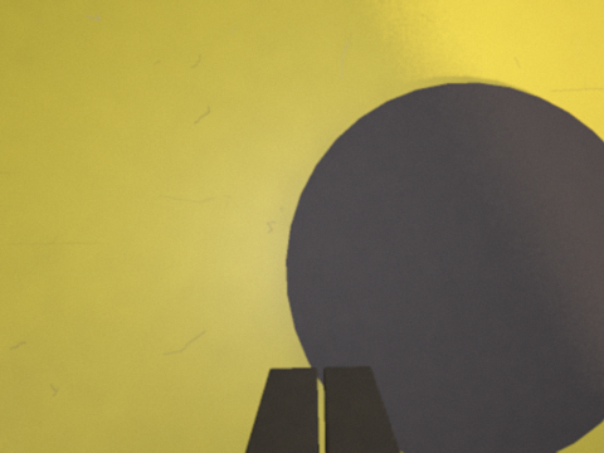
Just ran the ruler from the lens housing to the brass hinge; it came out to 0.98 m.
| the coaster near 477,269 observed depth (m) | 0.106 |
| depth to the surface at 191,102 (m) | 0.112 |
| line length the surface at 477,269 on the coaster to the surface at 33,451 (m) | 0.118 |
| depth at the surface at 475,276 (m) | 0.106 |
